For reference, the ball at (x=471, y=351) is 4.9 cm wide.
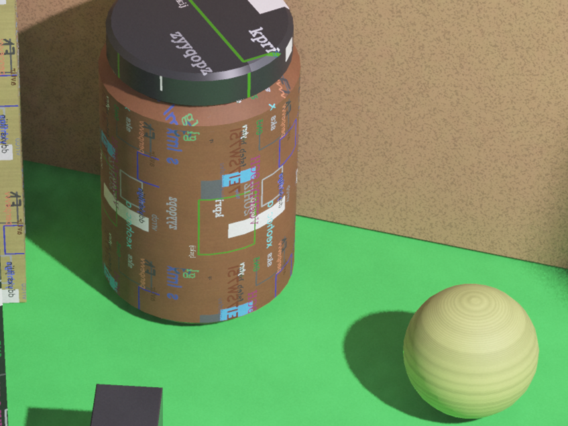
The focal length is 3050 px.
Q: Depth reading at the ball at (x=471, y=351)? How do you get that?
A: True size ~ 4.9 cm (given)
Endpoints: (422, 398), (518, 303)
Apparent size = sqrt((518 - 422)**2 + (398 - 303)**2) = 135 px
Depth = focal length * true size / apparent size = 3050 * 4.9 / 135 = 110.7 cm
